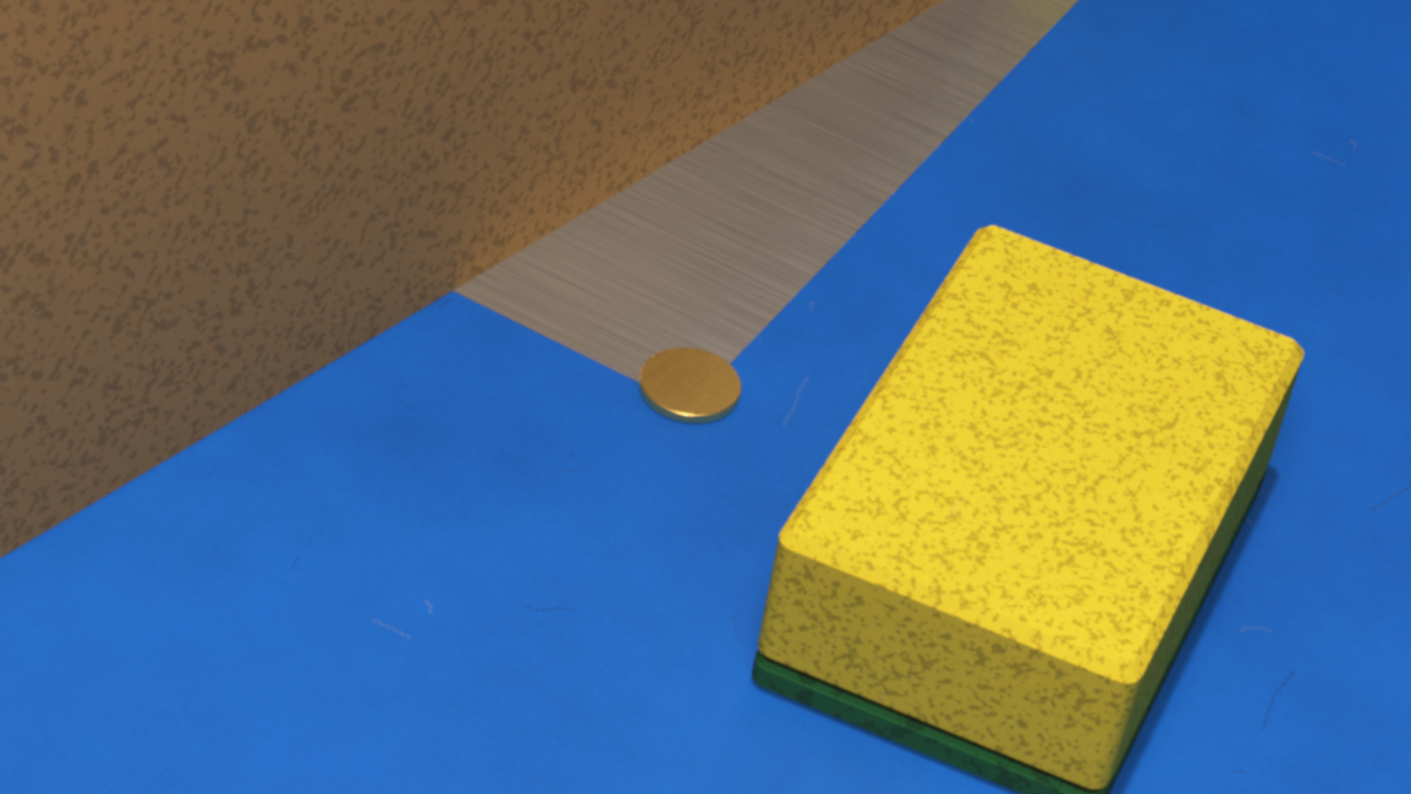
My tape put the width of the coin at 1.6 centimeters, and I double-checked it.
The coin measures 1.6 centimeters across.
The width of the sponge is 6 centimeters.
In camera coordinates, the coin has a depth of 56.4 centimeters.
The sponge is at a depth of 51.1 centimeters.
